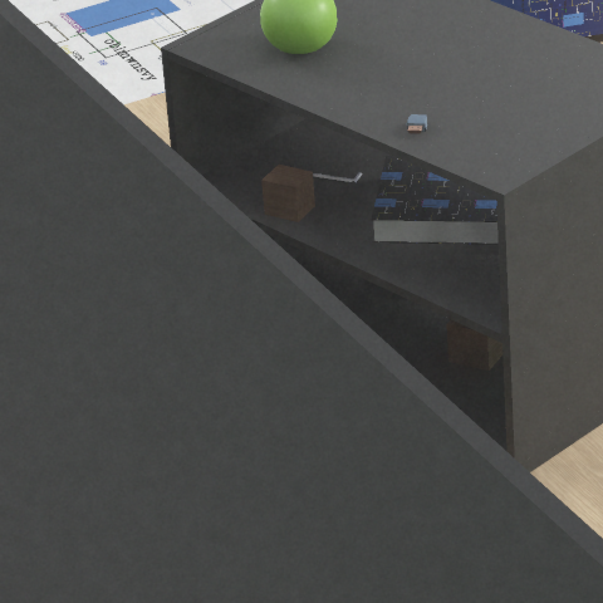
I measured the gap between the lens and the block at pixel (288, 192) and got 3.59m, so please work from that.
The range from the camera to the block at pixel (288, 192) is 3.59m.
